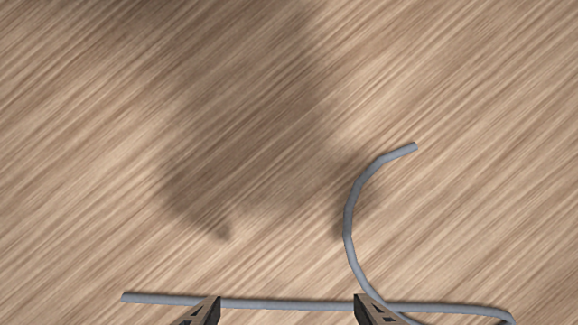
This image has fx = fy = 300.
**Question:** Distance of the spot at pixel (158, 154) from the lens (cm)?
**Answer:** 19.8

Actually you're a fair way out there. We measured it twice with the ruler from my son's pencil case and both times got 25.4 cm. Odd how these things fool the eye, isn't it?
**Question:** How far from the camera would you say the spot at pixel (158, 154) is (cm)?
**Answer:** 25.4

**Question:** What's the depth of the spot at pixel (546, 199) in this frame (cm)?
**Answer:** 26.2

